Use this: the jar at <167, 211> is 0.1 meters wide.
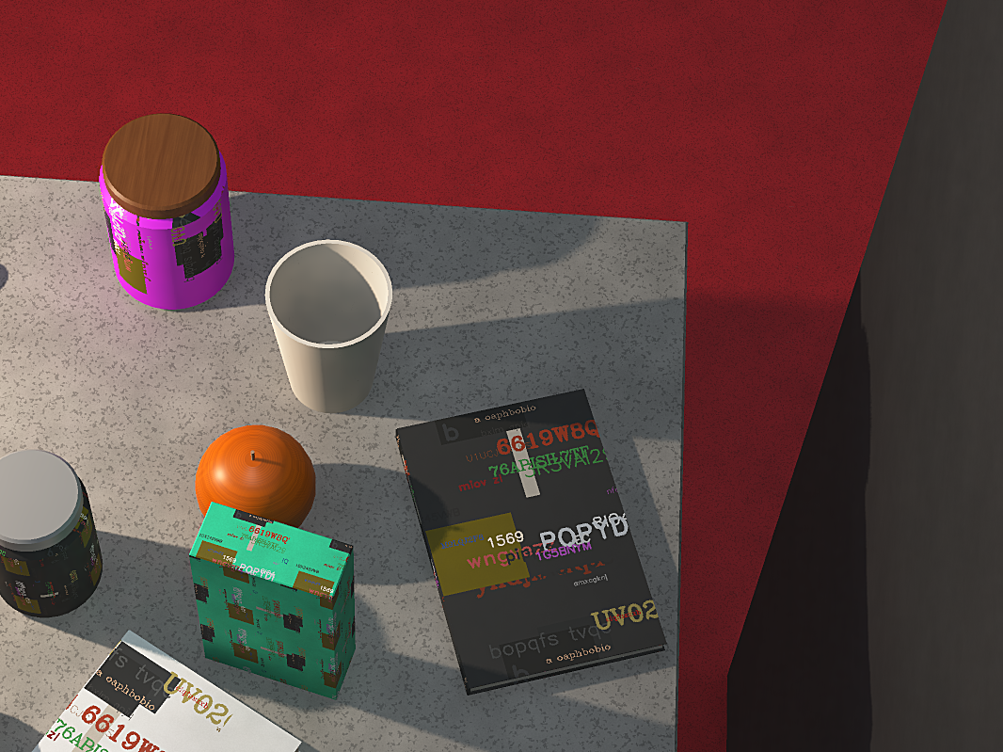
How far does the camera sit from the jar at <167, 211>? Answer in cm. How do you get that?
True size ≈ 10.0 cm (from the question)
Edge pixels: (106, 219), (229, 203)
Size in pixels = √((229 − 106)² + (219 − 203)²) = 124 px
Focal length ≈ 2410 px
Depth = focal length × true size / size in pixels = 2410 × 10.0 / 124 = 194.4 cm
